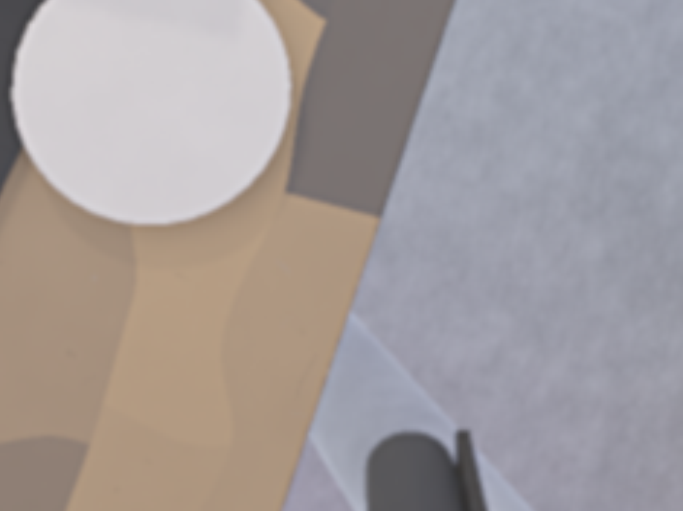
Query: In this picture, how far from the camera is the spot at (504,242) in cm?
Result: 130 centimeters
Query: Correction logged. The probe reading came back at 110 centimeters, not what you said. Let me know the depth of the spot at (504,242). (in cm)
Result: 110 centimeters
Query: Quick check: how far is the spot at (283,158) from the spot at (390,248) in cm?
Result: 77 centimeters
